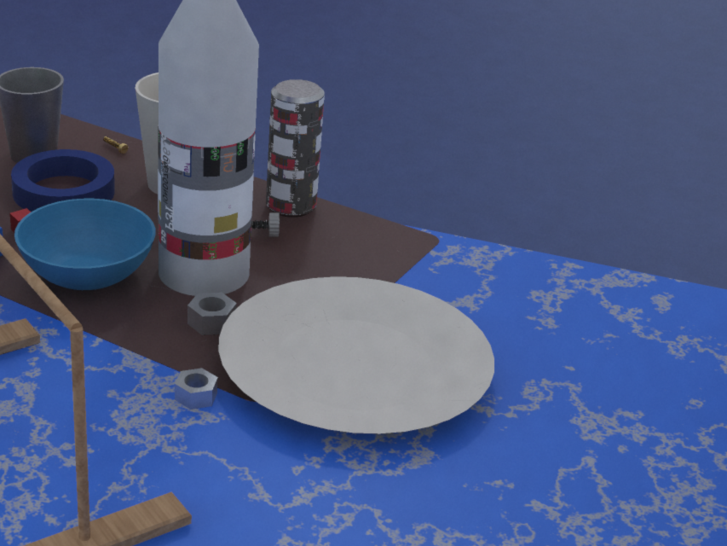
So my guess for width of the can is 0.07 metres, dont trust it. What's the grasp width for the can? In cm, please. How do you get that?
Depth ≈ 134.1 cm
Opposite edges: (268, 146), (319, 150)
Span in pixels = √((319 − 268)² + (150 − 146)²) = 51 px
Focal length ≈ 1330 px
True span = depth × span in pixels ÷ focal length = 134.1 × 51 ÷ 1330 = 5.1 cm
